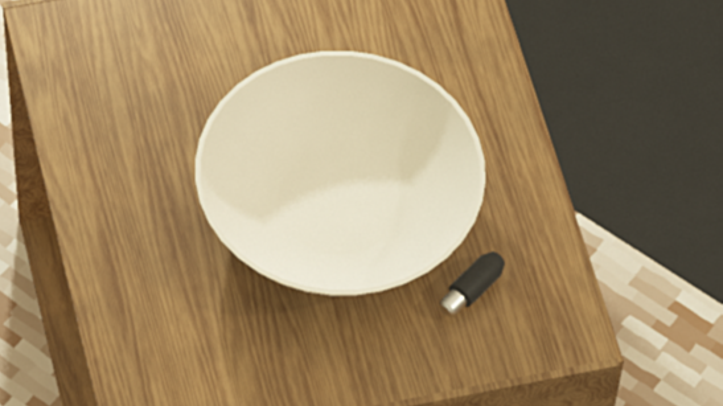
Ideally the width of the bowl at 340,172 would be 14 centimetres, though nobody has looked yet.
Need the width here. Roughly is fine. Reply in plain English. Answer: The physical width of the bowl at 340,172 comes out to 18 centimetres.
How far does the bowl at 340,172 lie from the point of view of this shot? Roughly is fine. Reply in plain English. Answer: The range from the camera to the bowl at 340,172 is 223 centimetres.
